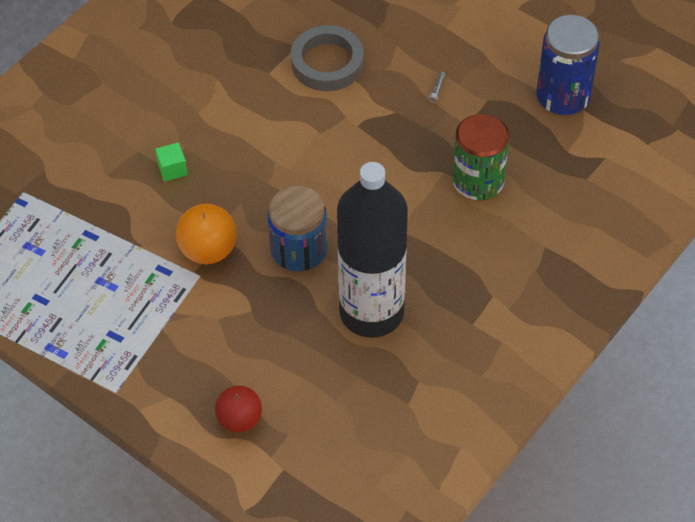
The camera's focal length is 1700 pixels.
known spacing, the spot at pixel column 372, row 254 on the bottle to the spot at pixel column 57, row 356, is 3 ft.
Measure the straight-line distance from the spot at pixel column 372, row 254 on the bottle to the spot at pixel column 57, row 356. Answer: 3 ft.
